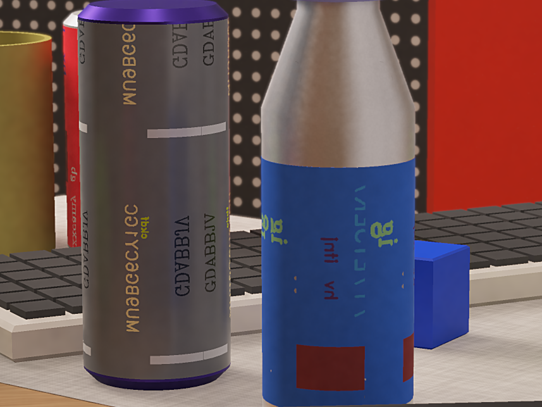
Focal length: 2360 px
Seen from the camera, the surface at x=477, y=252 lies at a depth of 39.2 in.
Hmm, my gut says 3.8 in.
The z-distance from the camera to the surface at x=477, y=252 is 39.2 in.
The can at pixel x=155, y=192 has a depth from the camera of 32.1 in.
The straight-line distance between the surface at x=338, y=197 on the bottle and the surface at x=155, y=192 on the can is 4.2 in.
